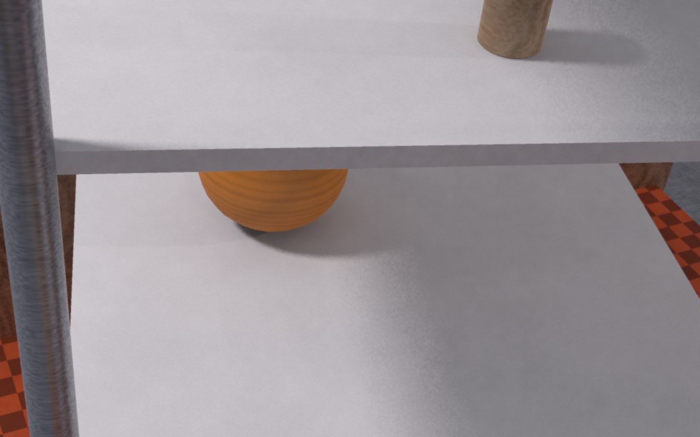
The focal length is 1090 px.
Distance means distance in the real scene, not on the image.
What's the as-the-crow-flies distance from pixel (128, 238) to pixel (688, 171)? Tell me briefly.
Around 217.3 cm.
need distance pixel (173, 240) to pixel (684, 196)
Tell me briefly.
Just about 207.6 cm.
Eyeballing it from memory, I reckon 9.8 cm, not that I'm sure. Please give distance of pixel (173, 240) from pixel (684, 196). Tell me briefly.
Close to 207.6 cm.
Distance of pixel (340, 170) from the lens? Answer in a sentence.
The depth is 42.4 cm.
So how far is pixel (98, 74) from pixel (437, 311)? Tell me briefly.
Close to 18.6 cm.
